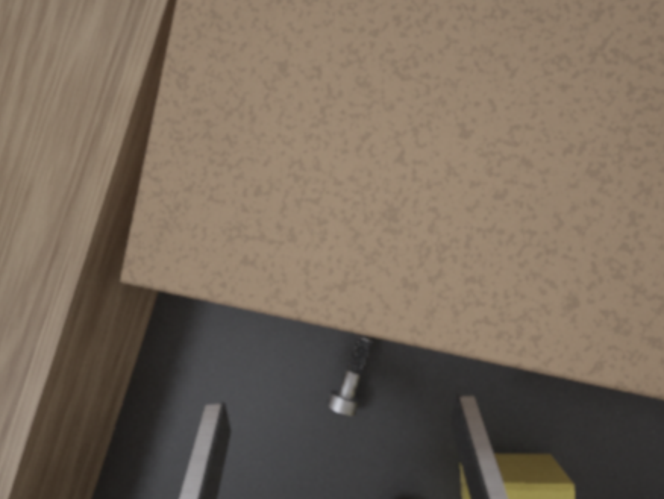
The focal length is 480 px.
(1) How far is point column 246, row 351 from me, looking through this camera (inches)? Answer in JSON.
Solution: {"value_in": 7.4}
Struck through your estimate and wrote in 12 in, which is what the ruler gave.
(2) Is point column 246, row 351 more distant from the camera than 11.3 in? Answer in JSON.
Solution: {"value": true}
